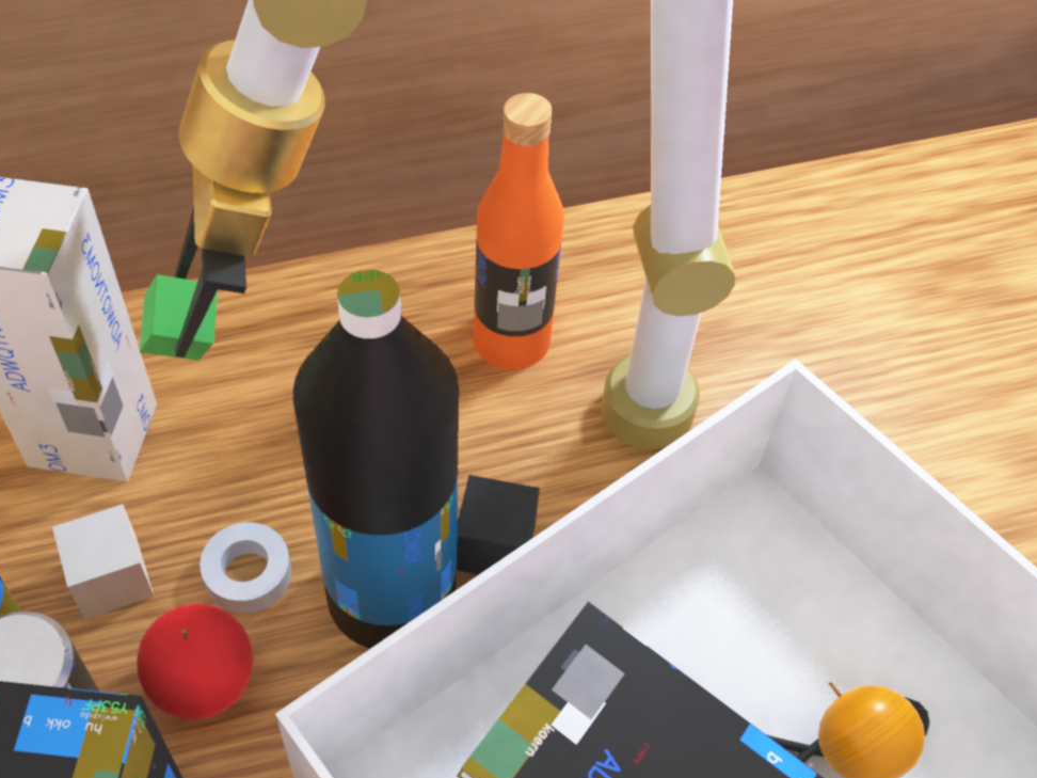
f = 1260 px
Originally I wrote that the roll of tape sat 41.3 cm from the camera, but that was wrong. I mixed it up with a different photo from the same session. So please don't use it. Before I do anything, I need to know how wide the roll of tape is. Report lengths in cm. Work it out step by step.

Depth ≈ 84.9 cm
Edges: (204, 581), (287, 554)
Size in pixels = √((287 - 204)² + (581 - 554)²) = 87 px
True size = depth · size in pixels / focal length = 84.9 · 87 / 1260 = 5.9 cm
